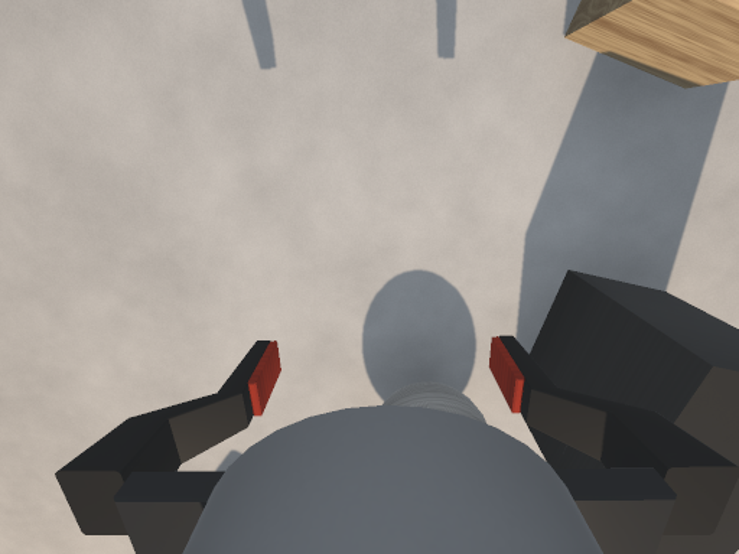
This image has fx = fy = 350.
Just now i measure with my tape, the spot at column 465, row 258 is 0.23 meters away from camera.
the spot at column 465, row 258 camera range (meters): 0.23
